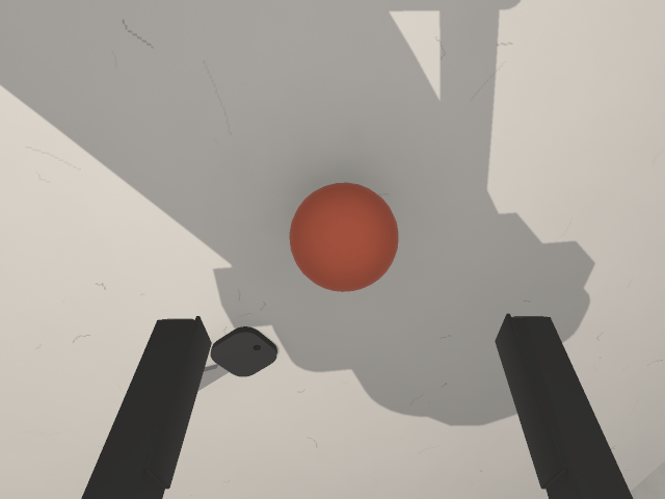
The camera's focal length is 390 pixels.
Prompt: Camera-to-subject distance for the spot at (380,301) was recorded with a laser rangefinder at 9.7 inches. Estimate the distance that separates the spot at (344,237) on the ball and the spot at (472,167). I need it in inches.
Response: Straight line: 3.4 inches.

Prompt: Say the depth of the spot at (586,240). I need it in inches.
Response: Depth: 9.3 inches.

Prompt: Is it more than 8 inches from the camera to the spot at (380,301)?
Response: yes

